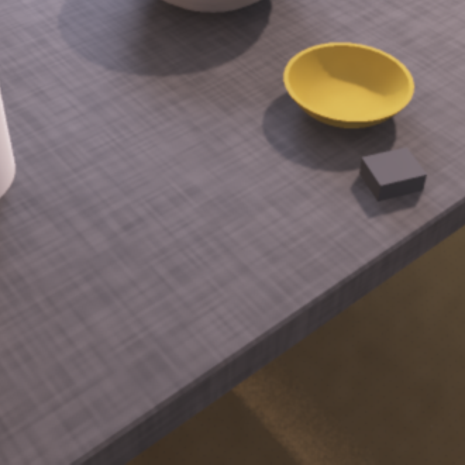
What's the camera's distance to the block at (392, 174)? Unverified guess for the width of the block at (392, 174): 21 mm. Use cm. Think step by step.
Physical size ~ 3.5 cm
Edges: (364, 180), (420, 167)
Apparent size = sqrt((420 - 364)**2 + (180 - 167)**2) = 57 px
Focal length ~ 840 px
Depth = focal length * physical size / apparent size = 840 * 3.5 / 57 = 51.6 cm
